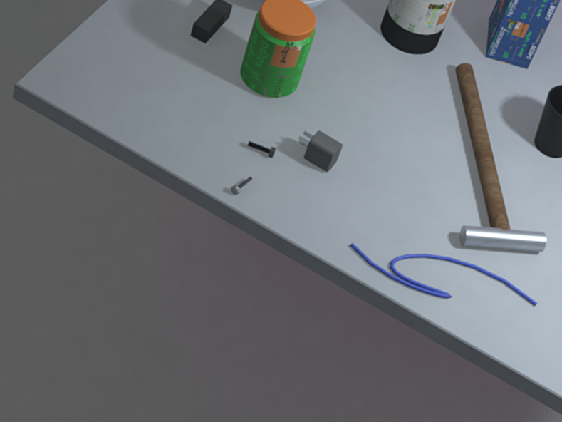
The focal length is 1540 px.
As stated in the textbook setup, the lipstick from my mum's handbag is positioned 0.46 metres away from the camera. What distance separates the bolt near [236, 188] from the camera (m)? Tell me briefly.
Looks like 1.95 metres.
